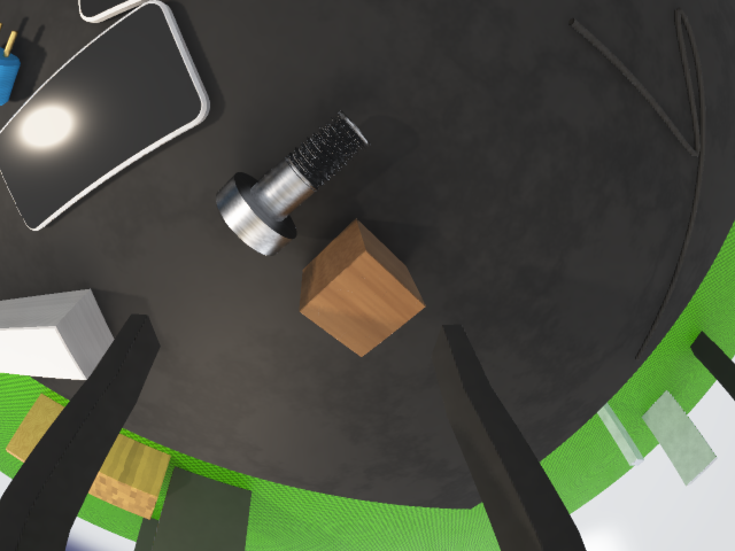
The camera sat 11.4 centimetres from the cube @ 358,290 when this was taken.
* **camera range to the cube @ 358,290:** 11.4 centimetres.
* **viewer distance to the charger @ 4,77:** 6.4 centimetres.
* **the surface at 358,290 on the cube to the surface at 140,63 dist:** 11.7 centimetres.
